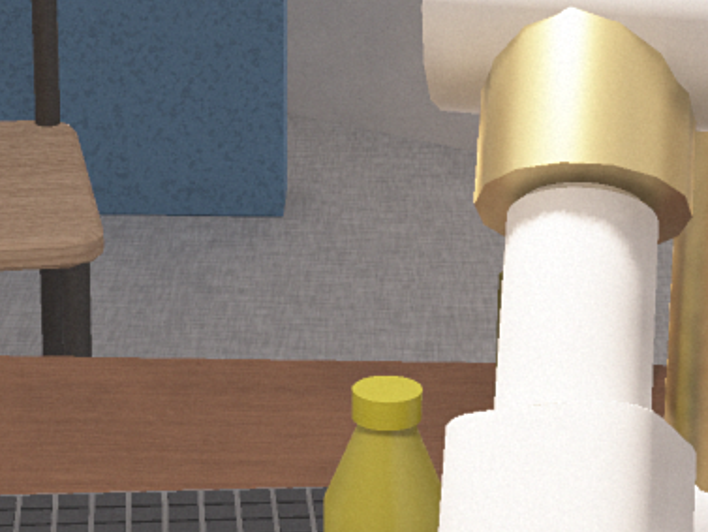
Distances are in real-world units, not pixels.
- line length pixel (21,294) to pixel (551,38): 3067 mm
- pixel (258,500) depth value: 1375 mm
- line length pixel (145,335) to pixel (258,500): 2211 mm
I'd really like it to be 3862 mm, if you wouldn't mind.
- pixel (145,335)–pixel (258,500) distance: 2211 mm
